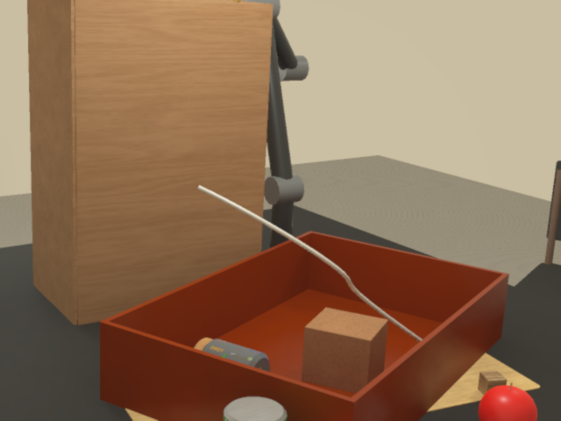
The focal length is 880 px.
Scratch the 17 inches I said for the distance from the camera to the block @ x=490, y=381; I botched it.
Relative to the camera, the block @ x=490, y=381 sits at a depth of 52 inches.
